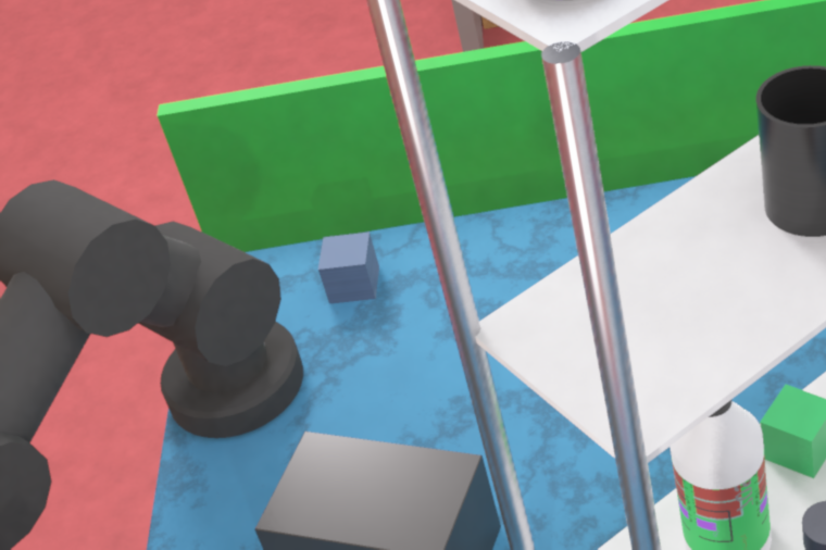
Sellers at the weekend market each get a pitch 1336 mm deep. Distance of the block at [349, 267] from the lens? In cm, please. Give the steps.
True size ≈ 6.1 cm
Edge pixels: (318, 271), (378, 264)
Size in the image = √((378 - 318)² + (271 - 264)²) = 60 px
Focal length ≈ 1500 px
Depth = focal length × true size / size in the image = 1500 × 6.1 / 60 = 152.5 cm
